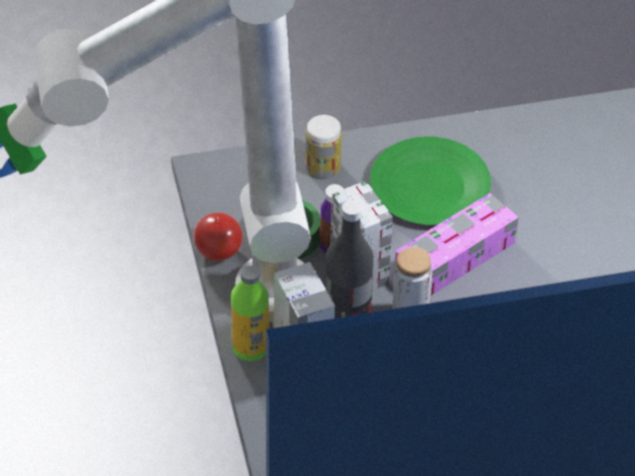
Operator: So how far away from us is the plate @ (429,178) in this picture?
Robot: 4.41 metres
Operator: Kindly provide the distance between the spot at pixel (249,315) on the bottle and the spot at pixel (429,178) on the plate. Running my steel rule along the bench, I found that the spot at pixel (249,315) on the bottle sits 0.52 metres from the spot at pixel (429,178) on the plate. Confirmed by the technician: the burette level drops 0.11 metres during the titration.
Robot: 0.52 metres
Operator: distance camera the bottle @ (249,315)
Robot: 4.03 metres
